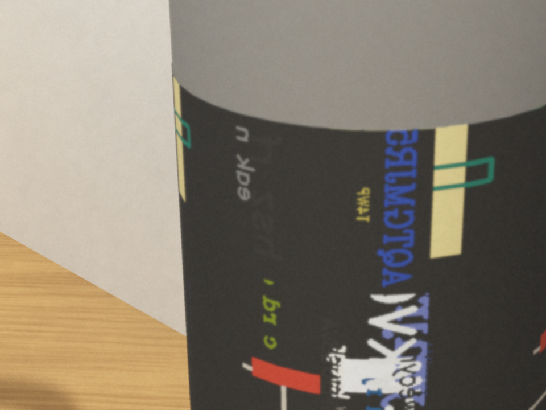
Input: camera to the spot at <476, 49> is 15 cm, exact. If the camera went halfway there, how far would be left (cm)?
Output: 7.5 cm.
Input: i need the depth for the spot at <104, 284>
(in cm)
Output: About 32.3 cm.
